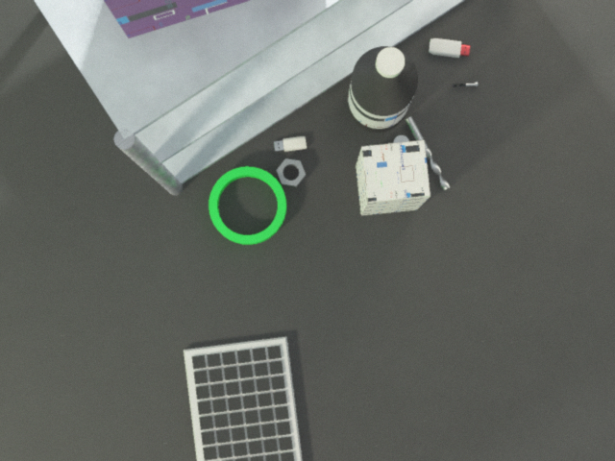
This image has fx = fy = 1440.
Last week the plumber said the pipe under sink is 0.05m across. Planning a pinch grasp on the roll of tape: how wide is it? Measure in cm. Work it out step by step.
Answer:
Depth: about 180.5 cm
Opposite edges: (220, 178), (275, 233)
Size in the image = sqrt((275 - 220)^2 + (233 - 178)^2) = 78 px
Actual size = depth * size in the image / focal length = 180.5 * 78 / 1440 = 9.8 cm
